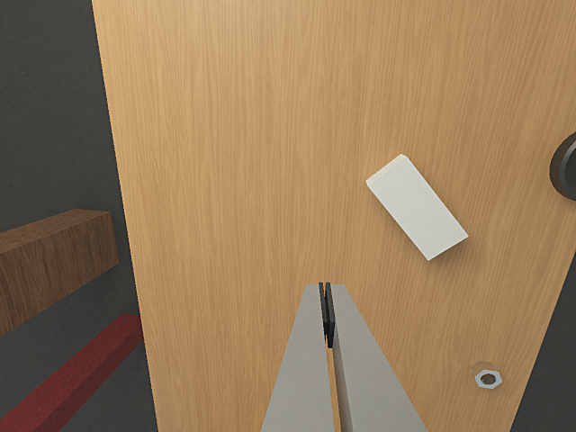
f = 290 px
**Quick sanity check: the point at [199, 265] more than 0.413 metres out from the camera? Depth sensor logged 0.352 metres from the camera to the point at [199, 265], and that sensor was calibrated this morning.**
No.

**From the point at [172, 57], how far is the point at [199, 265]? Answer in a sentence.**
The segment joining the point at [172, 57] and the point at [199, 265] has a length of 0.226 metres.

